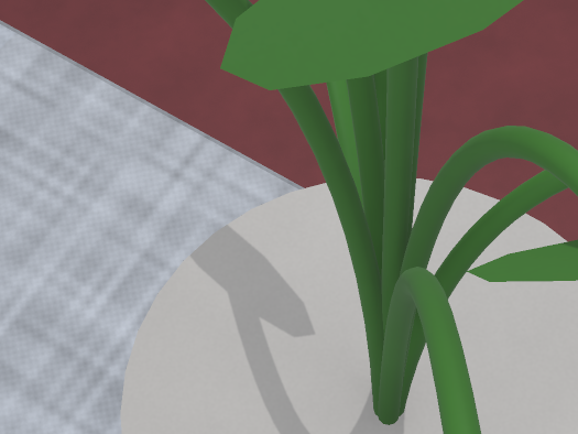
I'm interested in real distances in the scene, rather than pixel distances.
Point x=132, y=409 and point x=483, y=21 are 197 mm apart.
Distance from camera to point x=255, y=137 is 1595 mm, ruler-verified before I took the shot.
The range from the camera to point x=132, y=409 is 387 mm.
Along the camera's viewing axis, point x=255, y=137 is 1595 mm out.
